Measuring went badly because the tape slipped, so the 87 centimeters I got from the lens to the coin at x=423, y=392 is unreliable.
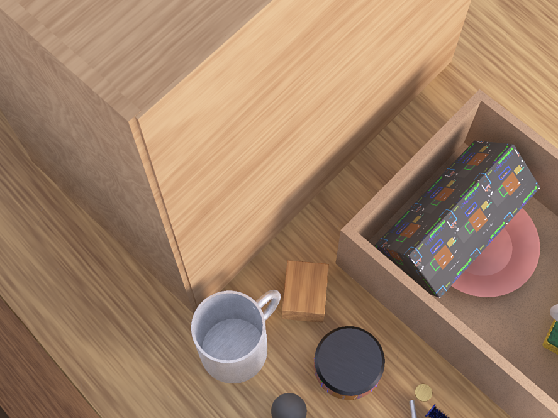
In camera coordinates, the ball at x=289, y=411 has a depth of 105.8 centimeters.
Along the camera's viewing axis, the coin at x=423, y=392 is 110.5 centimeters out.
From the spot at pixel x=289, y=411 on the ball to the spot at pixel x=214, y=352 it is 12.8 centimeters.
